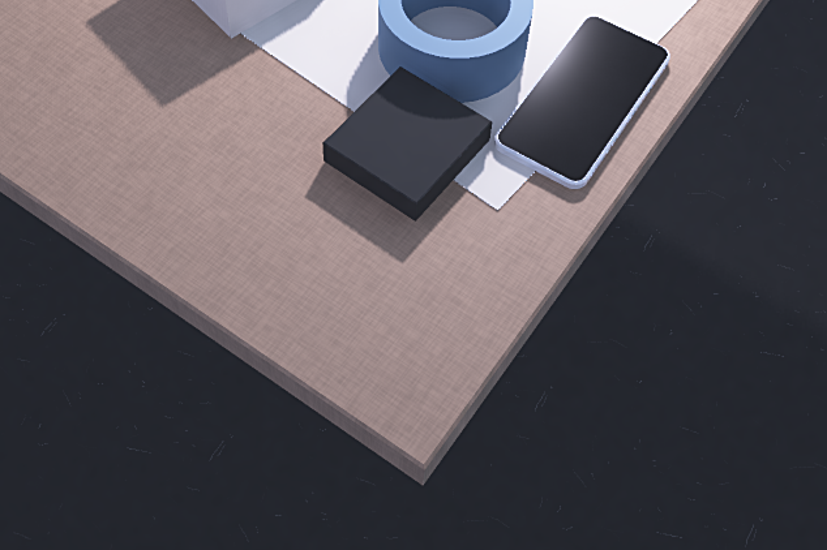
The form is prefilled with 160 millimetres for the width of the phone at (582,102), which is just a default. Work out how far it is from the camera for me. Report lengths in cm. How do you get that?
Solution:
Actual size ≈ 7.0 cm
Opposite edges: (542, 72), (624, 128)
Size in pixels = √((624 - 542)² + (128 - 72)²) = 99 px
Focal length ≈ 1140 px
Distance from the camera = focal length · actual size / size in pixels = 1140 · 7.0 / 99 = 80.6 cm
